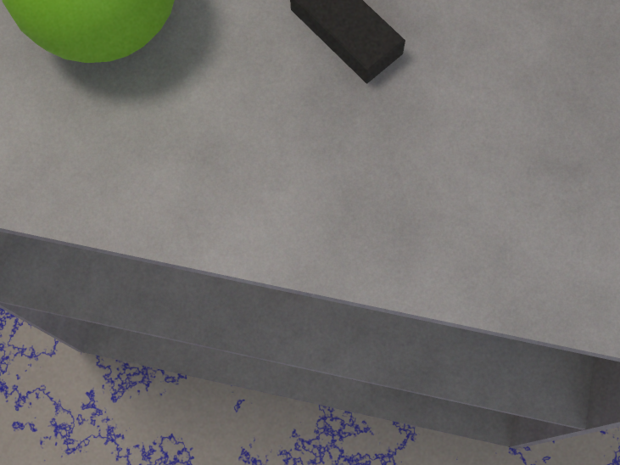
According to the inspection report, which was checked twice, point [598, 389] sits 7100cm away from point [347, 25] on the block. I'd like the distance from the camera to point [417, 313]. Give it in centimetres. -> 37.6cm, roughly.
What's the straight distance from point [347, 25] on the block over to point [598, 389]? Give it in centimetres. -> That 7100cm doesn't fit this picture. I'd estimate 34.7cm.
